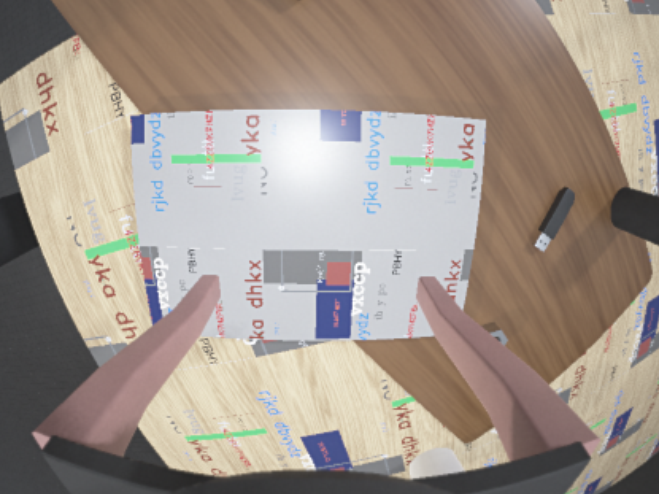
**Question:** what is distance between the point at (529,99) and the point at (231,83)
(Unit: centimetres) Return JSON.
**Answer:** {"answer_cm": 20.8}

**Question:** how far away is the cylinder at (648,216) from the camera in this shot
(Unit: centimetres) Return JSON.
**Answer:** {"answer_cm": 20.3}

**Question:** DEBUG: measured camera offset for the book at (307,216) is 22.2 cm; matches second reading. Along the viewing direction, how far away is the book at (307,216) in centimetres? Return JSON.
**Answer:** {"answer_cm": 22.2}

